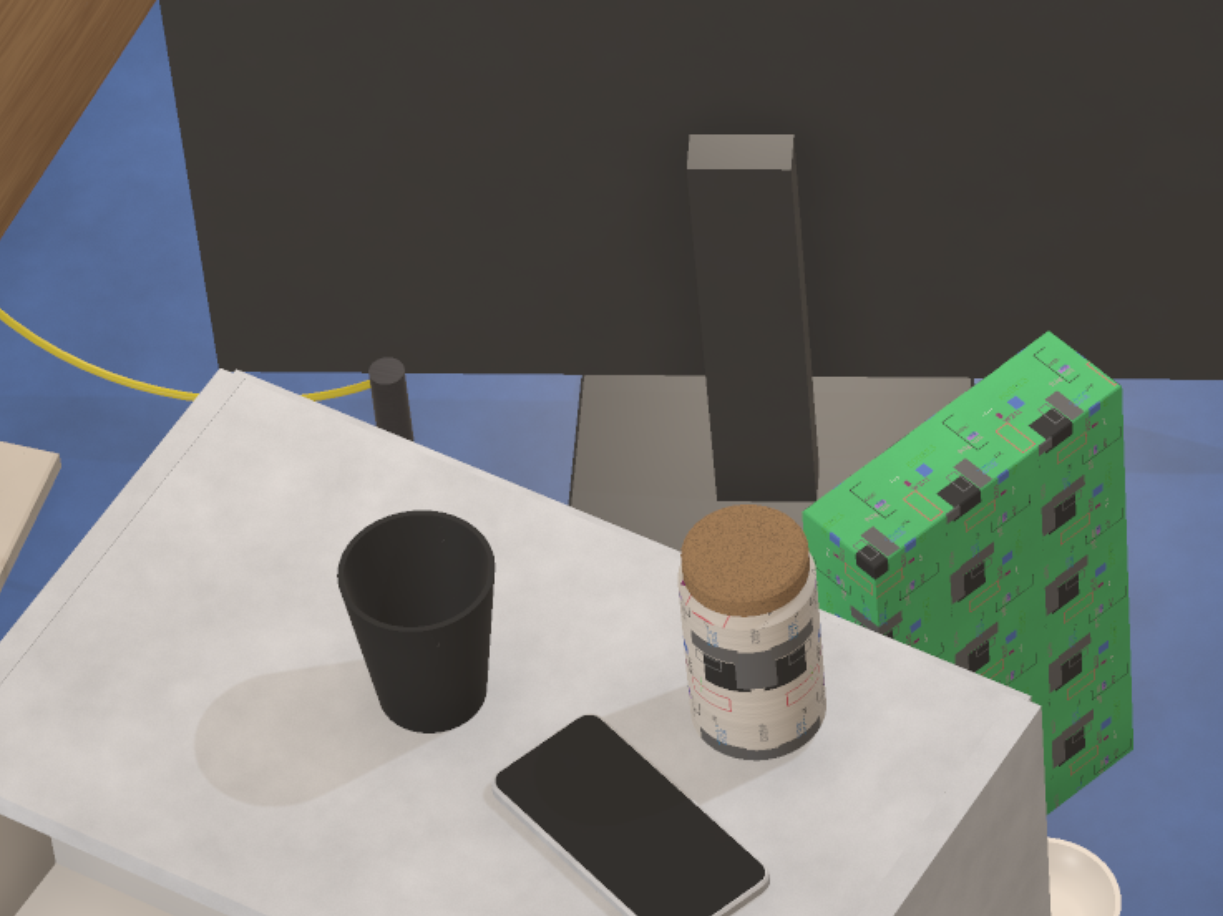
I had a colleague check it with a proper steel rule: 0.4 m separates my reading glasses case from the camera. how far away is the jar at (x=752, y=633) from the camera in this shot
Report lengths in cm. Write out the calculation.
Physical span ≈ 6.5 cm
Edge pixels: (684, 638), (818, 626)
Span in pixels = √((818 - 684)² + (638 - 626)²) = 135 px
Focal length ≈ 8010 px
Distance from the camera = focal length · physical span / span in pixels = 8010 · 6.5 / 135 = 385.7 cm
